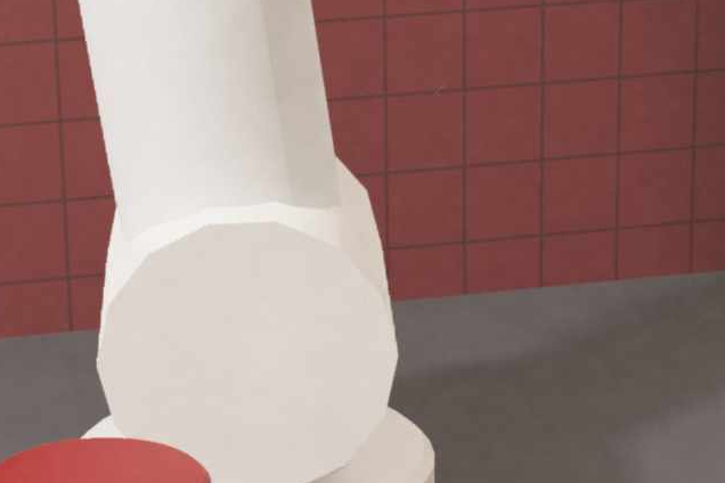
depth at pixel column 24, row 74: 132 cm
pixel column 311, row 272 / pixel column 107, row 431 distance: 14 cm
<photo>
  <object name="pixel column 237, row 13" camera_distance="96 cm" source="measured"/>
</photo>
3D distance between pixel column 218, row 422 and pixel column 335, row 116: 28 cm
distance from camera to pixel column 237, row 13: 96 cm
